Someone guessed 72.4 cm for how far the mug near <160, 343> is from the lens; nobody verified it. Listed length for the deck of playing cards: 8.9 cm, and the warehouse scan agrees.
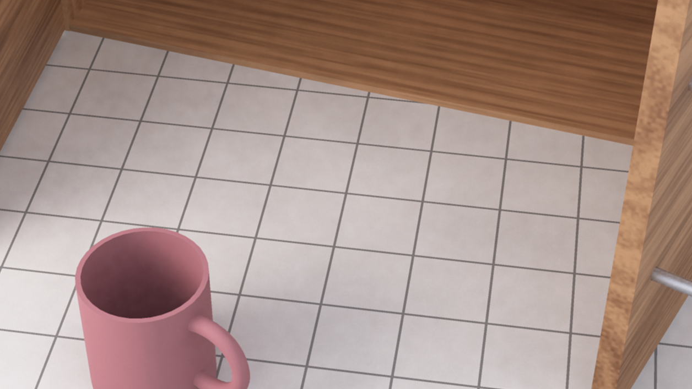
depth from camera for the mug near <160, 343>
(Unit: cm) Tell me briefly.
Somewhere near 83.9 centimeters.

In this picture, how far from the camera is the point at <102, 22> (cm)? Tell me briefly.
About 114.9 centimeters.

